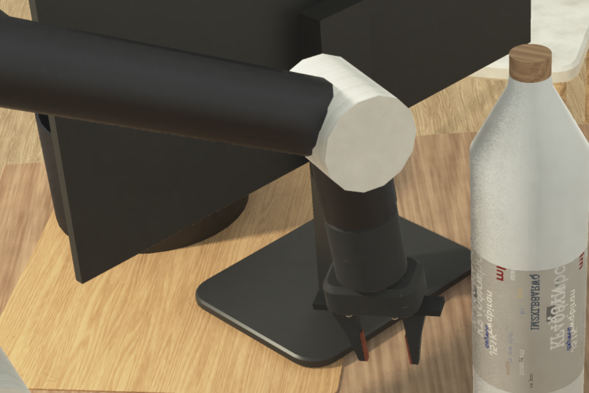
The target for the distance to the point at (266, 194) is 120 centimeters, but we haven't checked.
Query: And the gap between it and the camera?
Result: about 159 centimeters
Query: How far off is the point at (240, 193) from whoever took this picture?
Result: about 131.3 centimeters
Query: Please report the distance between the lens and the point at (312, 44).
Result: about 128.9 centimeters
